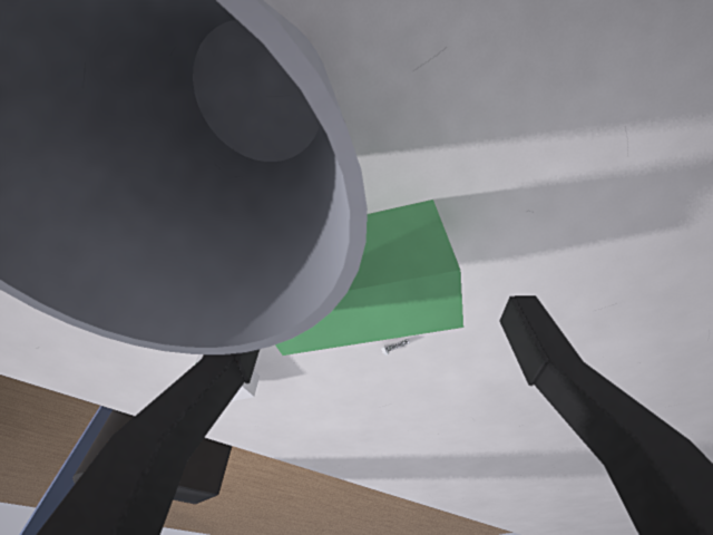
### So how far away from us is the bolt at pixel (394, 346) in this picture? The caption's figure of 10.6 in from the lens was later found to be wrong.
8.9 in

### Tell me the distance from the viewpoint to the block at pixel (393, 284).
4.6 in

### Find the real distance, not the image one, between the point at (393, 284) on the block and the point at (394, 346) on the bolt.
4.7 in

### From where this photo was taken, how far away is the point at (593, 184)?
5.9 in

